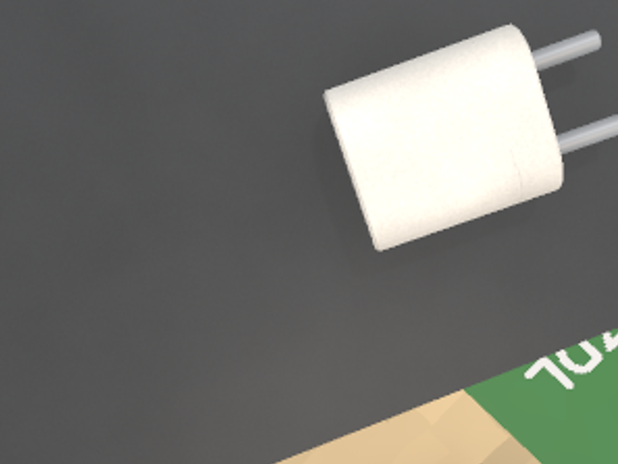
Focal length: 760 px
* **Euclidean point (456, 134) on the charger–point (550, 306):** 2 inches
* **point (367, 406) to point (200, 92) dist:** 3 inches
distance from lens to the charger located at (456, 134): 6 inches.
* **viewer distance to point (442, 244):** 7 inches
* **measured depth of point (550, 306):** 7 inches
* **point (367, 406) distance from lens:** 7 inches
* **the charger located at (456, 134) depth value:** 6 inches
